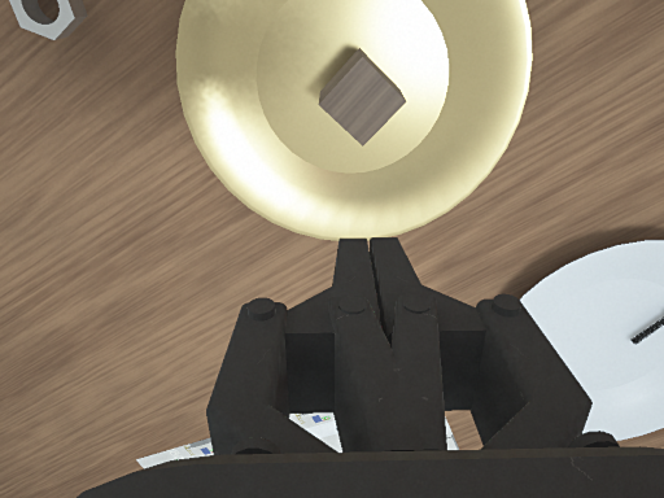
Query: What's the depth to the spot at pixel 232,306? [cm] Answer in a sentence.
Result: The spot at pixel 232,306 is at a depth of 39.4 centimetres.
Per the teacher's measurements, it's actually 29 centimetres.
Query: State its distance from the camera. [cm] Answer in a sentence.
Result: Relative to the camera, the spot at pixel 232,306 sits at a depth of 29 centimetres.
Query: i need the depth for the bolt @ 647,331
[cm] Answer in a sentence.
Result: The depth at the bolt @ 647,331 is 28.7 centimetres.
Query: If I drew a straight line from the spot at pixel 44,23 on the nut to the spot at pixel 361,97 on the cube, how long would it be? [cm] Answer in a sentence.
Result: As the crow flies, the spot at pixel 44,23 on the nut to the spot at pixel 361,97 on the cube is 13.5 centimetres.
